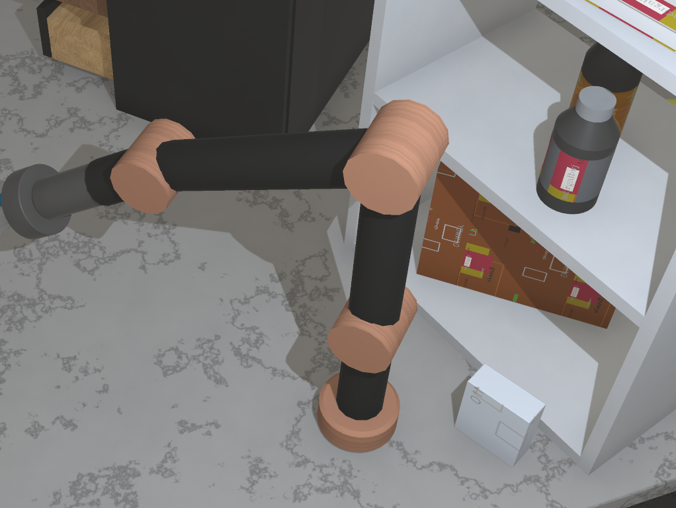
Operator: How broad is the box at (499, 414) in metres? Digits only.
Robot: 0.07
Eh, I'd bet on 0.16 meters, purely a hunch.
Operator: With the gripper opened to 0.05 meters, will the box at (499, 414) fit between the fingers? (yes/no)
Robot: no
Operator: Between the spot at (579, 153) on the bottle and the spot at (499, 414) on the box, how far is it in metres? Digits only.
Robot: 0.27
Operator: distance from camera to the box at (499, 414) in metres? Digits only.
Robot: 1.09
